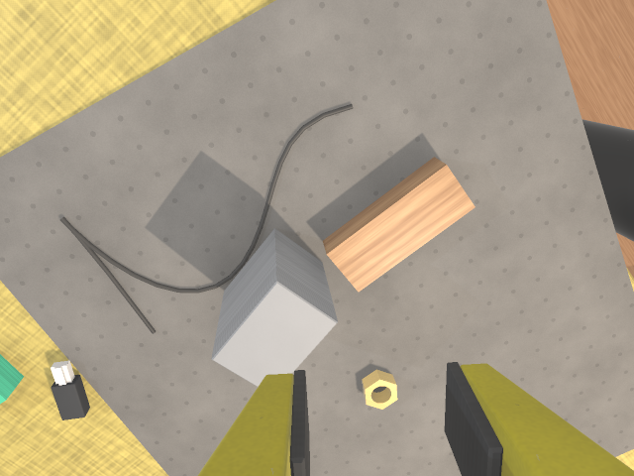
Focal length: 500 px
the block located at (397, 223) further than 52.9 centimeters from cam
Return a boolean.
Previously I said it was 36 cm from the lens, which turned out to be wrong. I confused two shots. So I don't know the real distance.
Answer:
false
